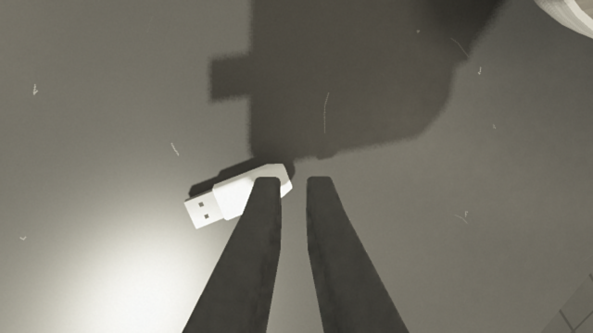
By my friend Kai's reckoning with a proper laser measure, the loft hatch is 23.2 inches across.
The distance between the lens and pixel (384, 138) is 5.4 inches.
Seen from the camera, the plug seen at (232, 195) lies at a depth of 4.6 inches.
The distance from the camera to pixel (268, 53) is 4.7 inches.
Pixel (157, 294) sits 5 inches from the camera.
